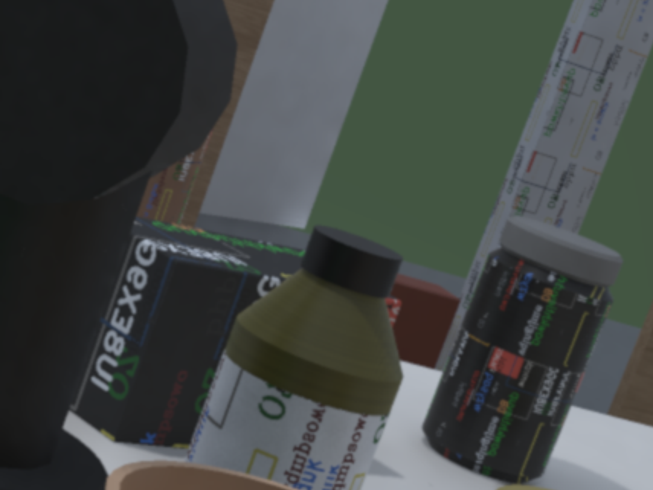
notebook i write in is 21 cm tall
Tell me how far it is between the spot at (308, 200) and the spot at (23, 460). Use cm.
538.4
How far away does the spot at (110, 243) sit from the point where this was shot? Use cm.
53.6
